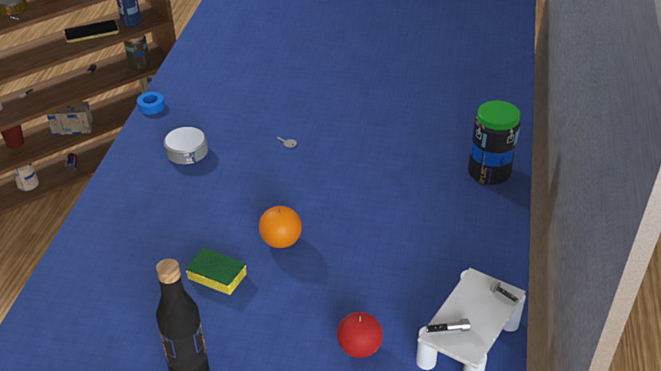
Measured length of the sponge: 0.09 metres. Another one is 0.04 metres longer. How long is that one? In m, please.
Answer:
0.13 metres.
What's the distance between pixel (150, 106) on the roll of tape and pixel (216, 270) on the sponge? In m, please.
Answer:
0.52 metres.
